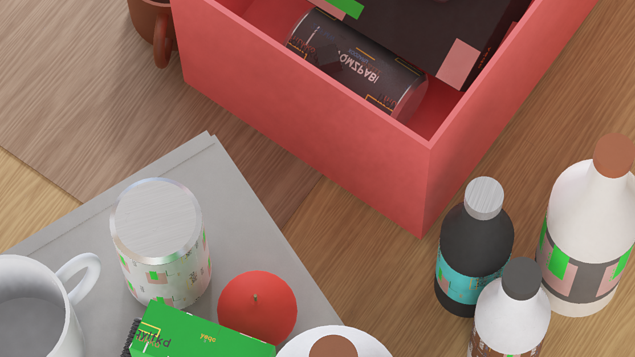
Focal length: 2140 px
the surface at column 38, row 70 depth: 1.94 meters
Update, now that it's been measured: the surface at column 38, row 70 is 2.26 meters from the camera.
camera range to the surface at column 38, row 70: 2.26 meters
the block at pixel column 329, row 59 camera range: 2.15 meters
